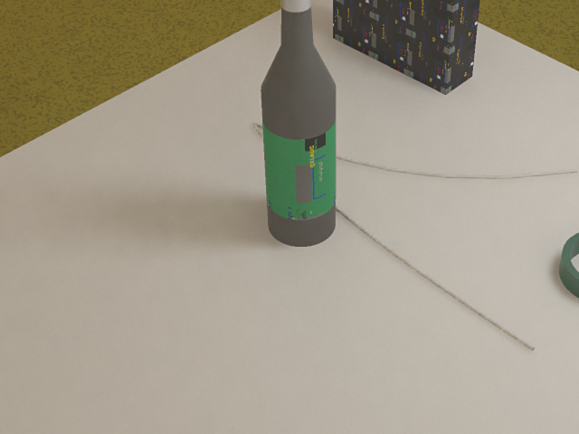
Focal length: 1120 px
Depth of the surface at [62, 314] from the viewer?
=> about 1161 mm
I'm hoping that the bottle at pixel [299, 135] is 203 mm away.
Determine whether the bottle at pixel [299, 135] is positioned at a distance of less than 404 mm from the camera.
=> nope
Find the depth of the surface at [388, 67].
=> about 1473 mm
